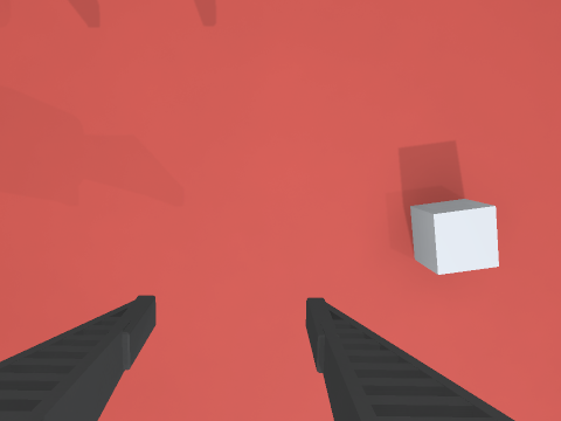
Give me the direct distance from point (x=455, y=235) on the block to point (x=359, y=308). 0.079 metres
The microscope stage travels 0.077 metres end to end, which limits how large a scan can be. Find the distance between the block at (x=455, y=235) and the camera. 0.251 metres
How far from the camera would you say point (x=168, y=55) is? 0.259 metres
